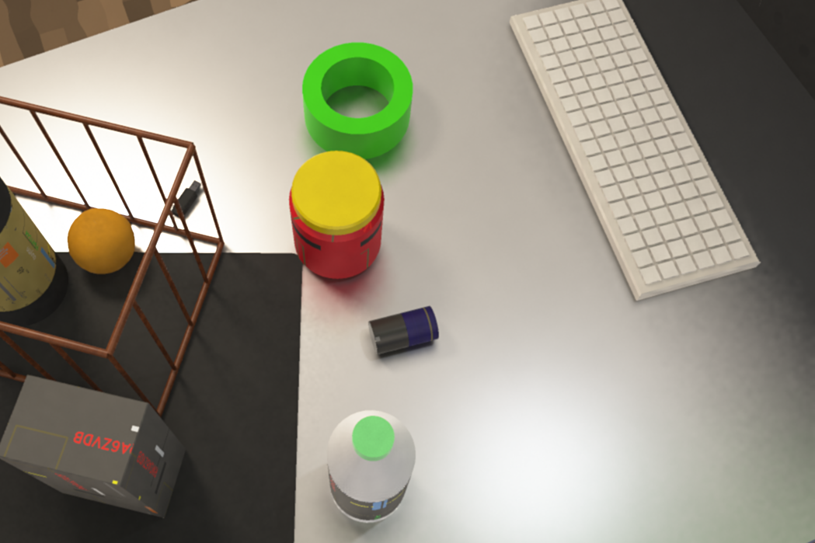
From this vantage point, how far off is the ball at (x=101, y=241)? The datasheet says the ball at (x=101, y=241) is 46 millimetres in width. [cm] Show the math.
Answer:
Real span = 4.6 cm, as given
Opposite edges: (67, 241), (134, 241)
Span in the image = 134 - 67 = 67 px
Focal length ~ 850 px
Depth = focal length * real span / span in the image = 850 * 4.6 / 67 = 58.4 cm
